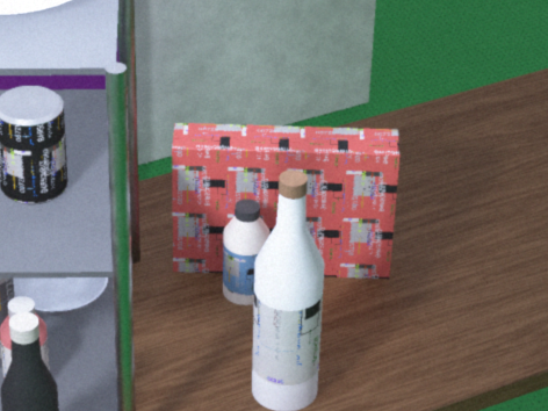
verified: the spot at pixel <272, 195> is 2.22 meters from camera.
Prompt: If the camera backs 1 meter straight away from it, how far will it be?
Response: Going by the figure you gave, it's 3.22 meters.

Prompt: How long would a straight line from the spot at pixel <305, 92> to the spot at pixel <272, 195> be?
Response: 1.5 meters

